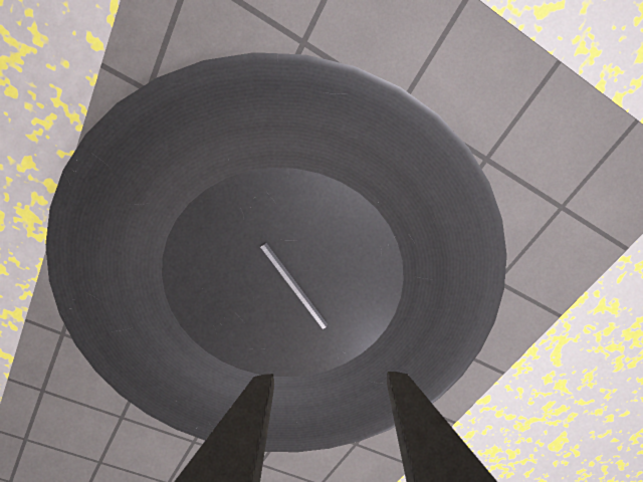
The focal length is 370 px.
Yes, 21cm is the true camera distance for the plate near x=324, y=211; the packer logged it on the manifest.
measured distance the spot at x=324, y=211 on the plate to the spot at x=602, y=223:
16.8cm
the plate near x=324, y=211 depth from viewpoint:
21cm
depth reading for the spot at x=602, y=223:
22.2cm
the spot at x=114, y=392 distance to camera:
26.8cm
